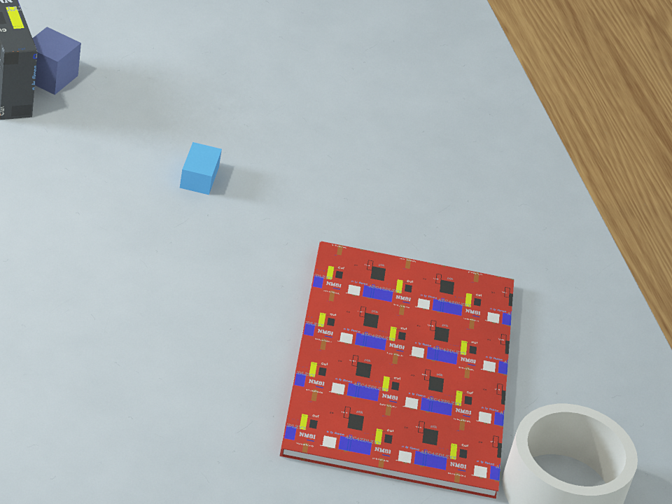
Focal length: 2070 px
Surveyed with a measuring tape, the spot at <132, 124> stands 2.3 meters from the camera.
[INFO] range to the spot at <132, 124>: 2.3 meters
